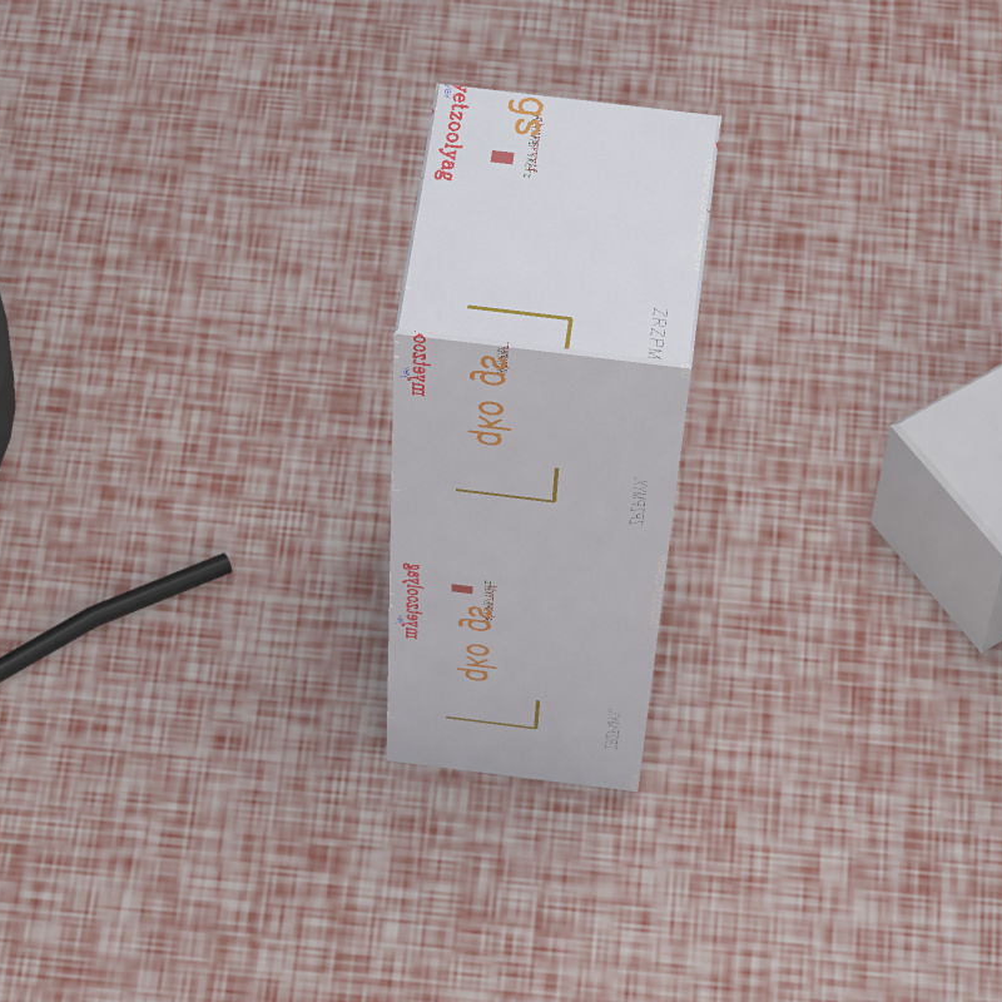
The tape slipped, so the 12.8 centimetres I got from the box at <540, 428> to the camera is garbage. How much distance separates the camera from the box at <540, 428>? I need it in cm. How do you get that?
Real size ≈ 6.4 cm
Endpoints: (392, 418), (680, 454)
Apparent size = √((680 − 392)² + (454 − 418)²) = 290 px
Focal length ≈ 3950 px
Distance = focal length × real size / apparent size = 3950 × 6.4 / 290 = 87.2 cm
